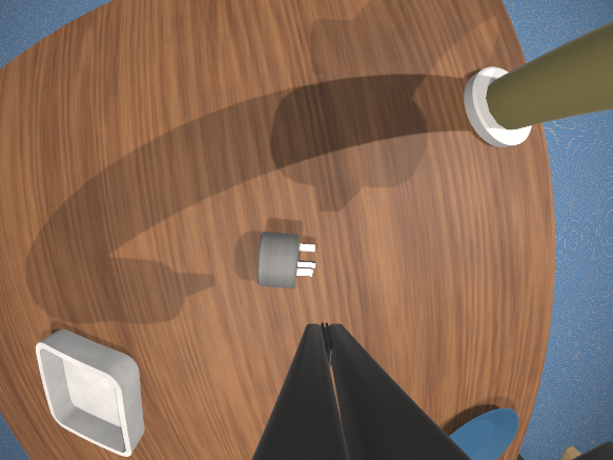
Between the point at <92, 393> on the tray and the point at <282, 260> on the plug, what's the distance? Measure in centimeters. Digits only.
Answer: 33.3
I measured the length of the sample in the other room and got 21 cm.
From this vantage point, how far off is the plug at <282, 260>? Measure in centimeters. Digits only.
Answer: 23
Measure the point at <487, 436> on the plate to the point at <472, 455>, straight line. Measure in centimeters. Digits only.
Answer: 4.2
